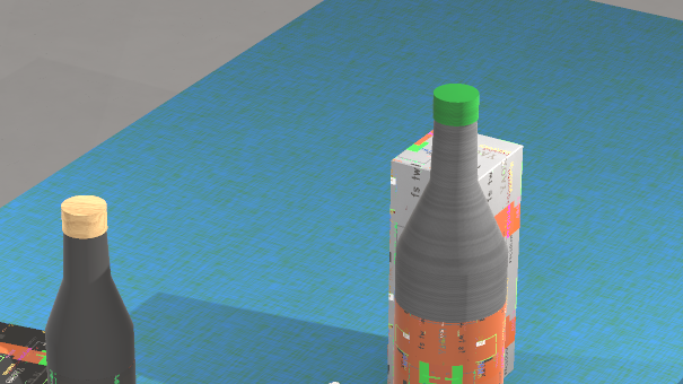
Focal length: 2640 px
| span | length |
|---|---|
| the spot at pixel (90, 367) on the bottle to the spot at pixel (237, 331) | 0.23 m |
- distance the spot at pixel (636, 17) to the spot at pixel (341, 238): 0.41 m
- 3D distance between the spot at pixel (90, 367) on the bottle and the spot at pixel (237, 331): 0.23 m
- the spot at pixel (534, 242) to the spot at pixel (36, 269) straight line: 0.31 m
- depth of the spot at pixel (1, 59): 3.18 m
